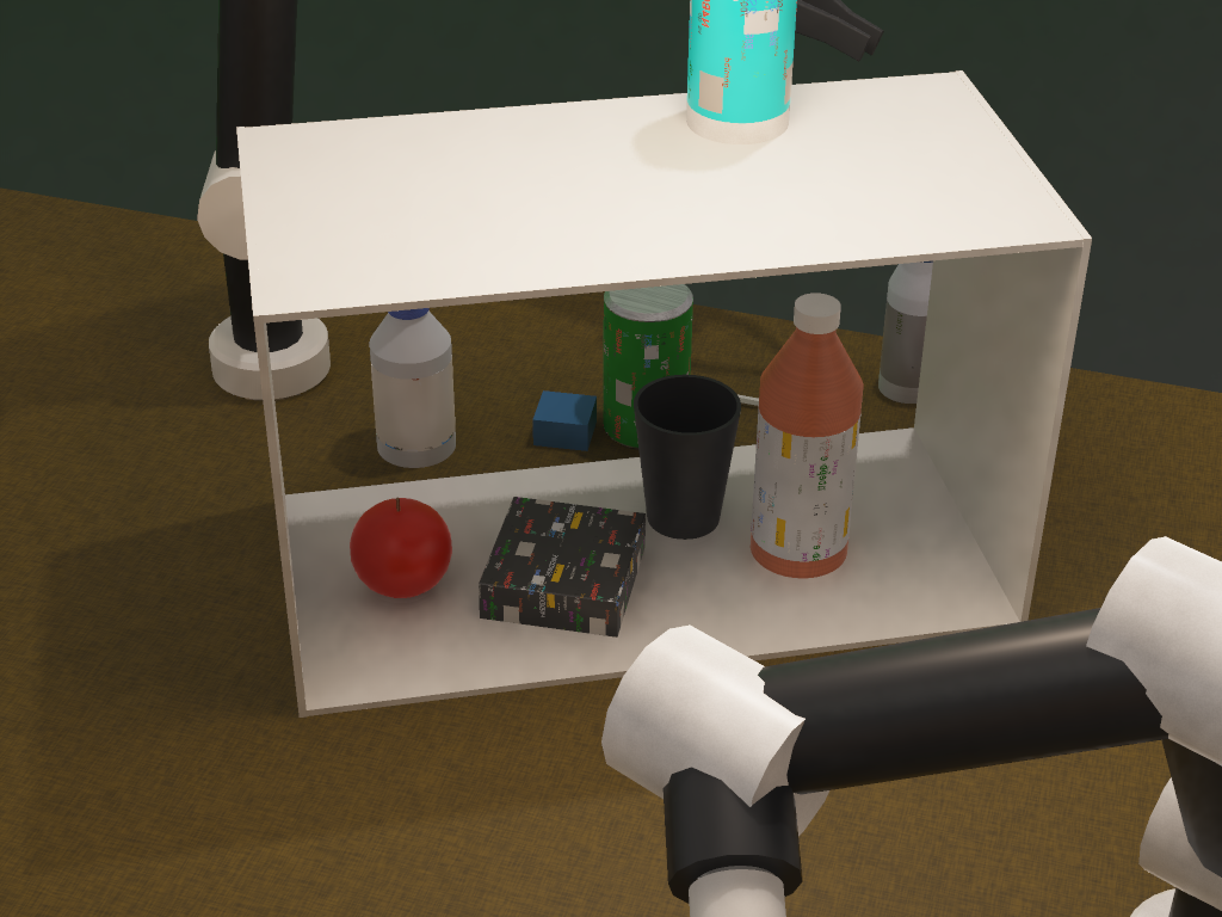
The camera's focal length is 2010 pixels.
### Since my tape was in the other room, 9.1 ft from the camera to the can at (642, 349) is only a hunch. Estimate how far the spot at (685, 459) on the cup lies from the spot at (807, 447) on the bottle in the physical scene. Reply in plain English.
That's roughly 0.3 ft.

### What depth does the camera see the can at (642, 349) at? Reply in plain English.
Looks like 4.8 ft.

